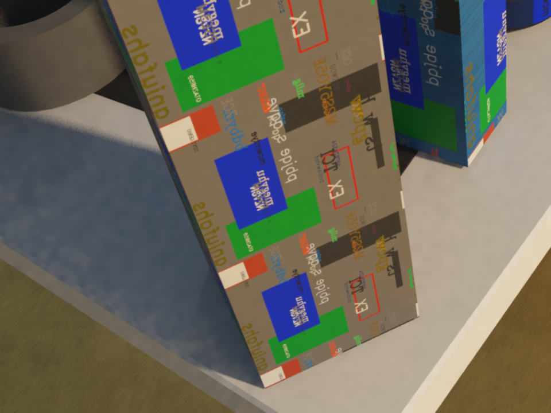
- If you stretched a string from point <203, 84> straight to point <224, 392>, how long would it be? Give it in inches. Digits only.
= 6.7
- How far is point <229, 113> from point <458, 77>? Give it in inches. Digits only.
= 5.9
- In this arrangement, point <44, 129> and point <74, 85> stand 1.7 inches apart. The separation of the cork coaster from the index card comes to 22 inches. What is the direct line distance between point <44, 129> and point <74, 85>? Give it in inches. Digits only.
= 1.7
